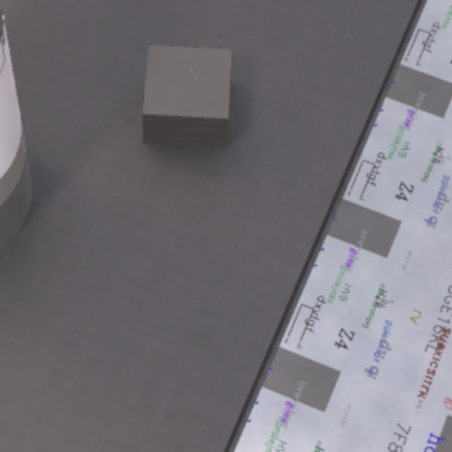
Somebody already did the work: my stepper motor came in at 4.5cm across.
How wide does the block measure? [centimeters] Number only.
4
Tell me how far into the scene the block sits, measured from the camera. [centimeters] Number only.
76.3
